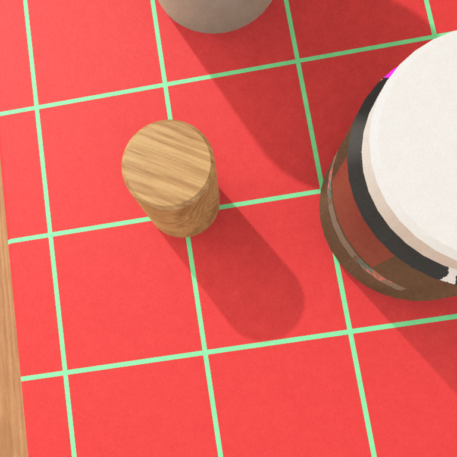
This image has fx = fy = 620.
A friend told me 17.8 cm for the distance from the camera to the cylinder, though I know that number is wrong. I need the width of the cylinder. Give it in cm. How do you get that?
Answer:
Depth ~ 21.0 cm
Edges: (126, 185), (216, 172)
Size in pixels = sqrt((216 - 126)**2 + (185 - 172)**2) = 91 px
True size = depth * size in pixels / focal length = 21.0 * 91 / 620 = 3.1 cm
